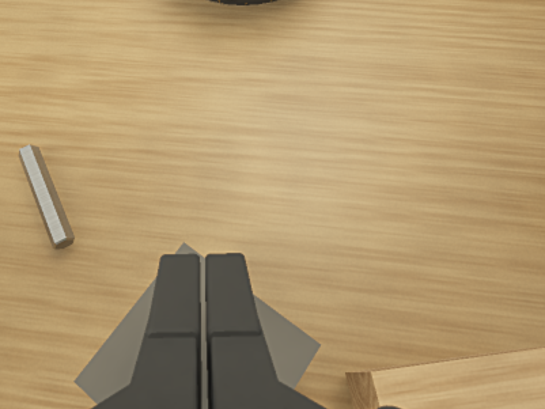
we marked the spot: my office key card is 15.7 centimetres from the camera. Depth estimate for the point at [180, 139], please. roughly 17.9 centimetres
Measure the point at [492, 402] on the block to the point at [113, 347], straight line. roughly 9.7 centimetres
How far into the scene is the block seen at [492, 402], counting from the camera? roughly 12.7 centimetres
